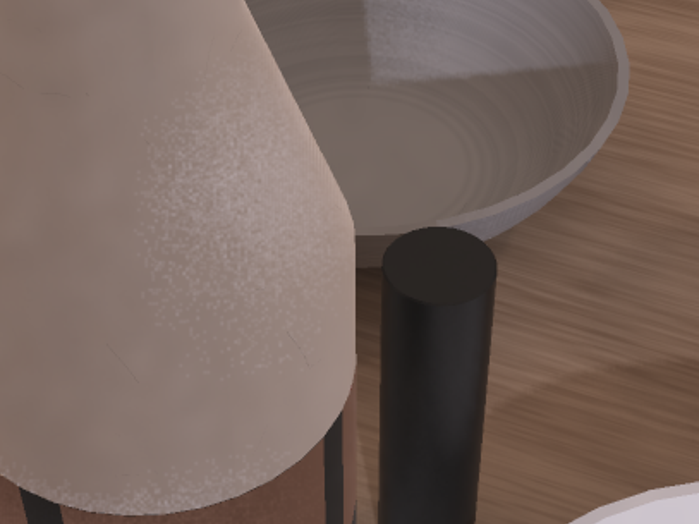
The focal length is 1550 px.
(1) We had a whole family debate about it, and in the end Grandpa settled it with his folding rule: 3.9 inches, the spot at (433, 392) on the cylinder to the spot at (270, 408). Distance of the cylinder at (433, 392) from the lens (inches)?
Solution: It's 11.8 inches away.
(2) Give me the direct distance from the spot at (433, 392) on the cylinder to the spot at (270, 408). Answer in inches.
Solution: You said it's 3.9 inches.
